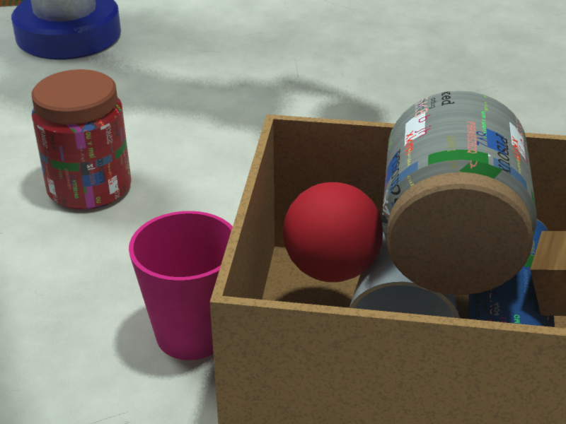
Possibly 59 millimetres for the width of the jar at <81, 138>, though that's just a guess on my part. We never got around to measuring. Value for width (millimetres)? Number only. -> 70
